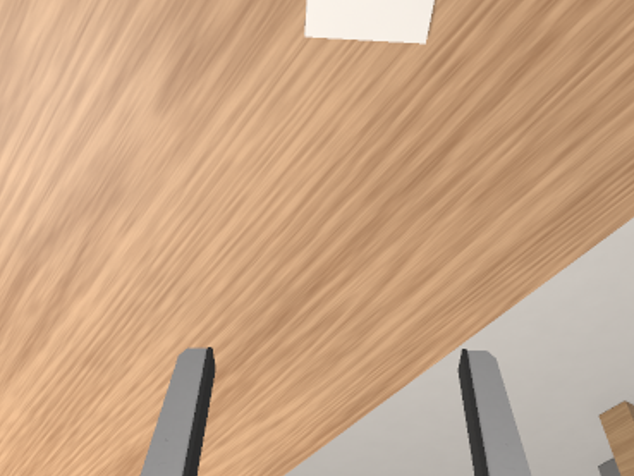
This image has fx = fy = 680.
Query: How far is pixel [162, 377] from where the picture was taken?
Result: About 0.433 m
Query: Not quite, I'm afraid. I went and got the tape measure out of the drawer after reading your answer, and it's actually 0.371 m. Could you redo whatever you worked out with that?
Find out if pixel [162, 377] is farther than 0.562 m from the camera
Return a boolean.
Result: False
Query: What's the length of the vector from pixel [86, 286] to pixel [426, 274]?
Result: About 0.16 m
